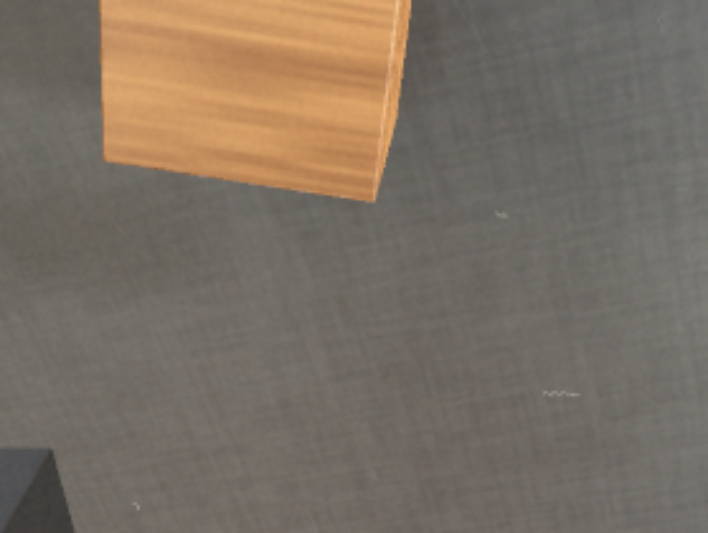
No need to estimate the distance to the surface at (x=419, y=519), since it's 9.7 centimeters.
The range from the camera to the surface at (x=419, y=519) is 9.7 centimeters.
